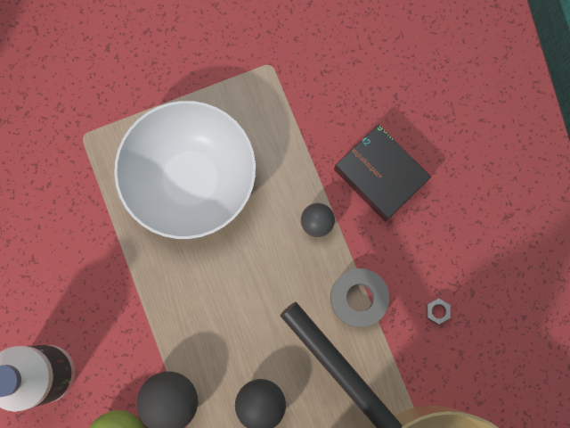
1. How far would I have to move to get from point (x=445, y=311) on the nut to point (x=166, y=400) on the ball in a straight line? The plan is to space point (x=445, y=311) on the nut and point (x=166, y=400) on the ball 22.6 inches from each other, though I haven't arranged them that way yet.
Close to 13 inches.
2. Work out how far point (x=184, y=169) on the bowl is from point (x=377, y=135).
The distance is about 9.1 inches.
